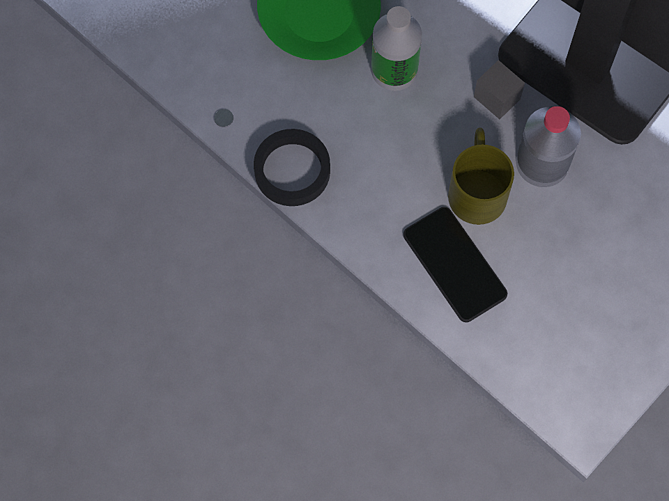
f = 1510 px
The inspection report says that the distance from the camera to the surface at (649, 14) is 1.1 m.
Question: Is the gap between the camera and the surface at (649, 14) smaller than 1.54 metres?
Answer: Yes

